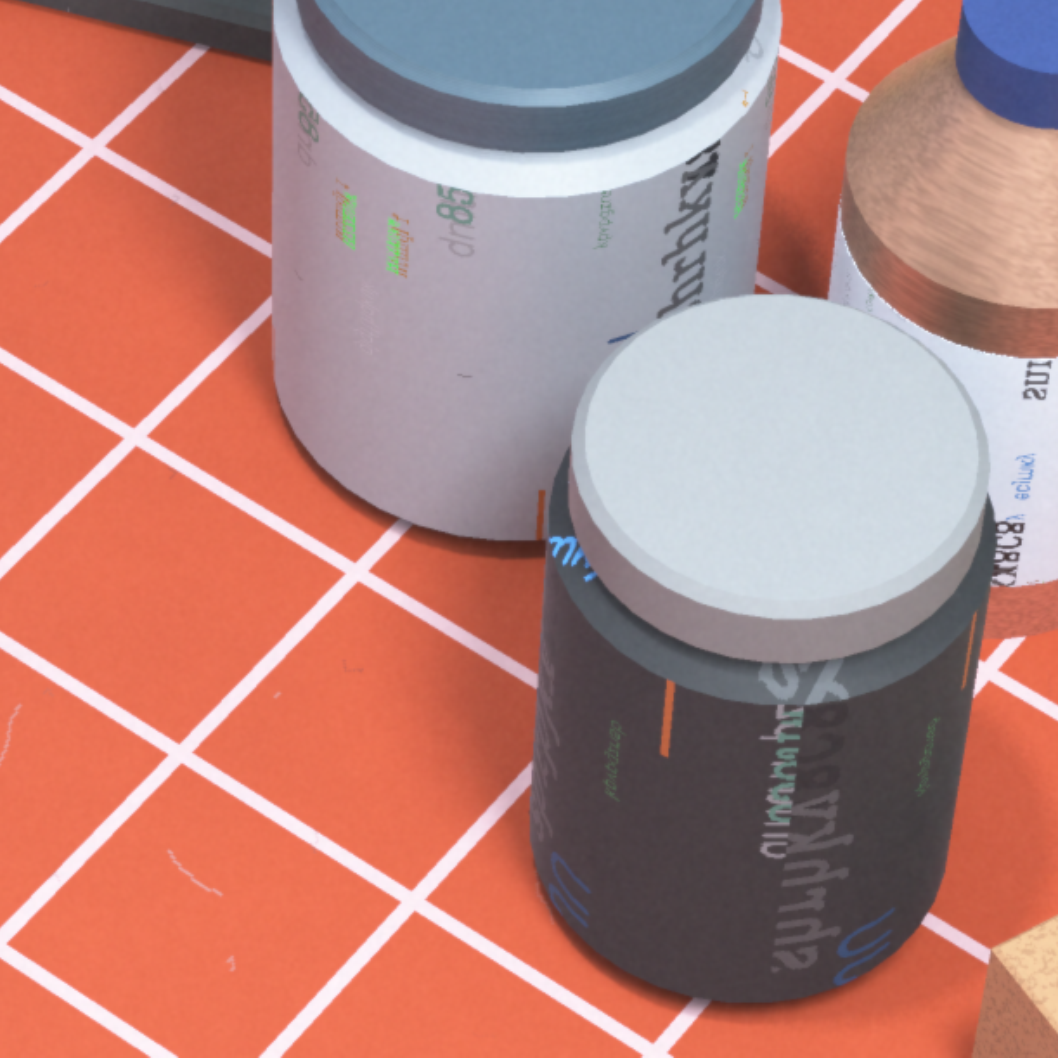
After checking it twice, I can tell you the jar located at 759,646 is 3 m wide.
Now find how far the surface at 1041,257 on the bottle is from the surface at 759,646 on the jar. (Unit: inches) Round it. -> Approx. 4 in.
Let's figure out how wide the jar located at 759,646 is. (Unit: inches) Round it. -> That 3 m doesn't fit this picture. I'd estimate 3 in.
